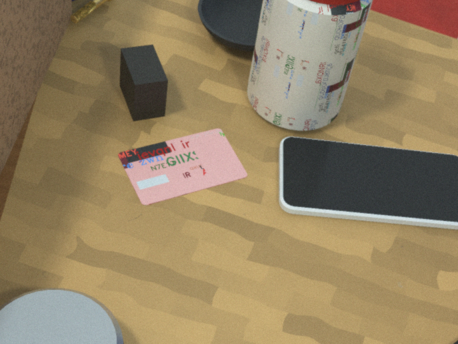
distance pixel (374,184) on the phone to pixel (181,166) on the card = 15 centimeters
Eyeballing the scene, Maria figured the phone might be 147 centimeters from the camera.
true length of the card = 8 centimeters
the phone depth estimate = 70 centimeters
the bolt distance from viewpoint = 77 centimeters
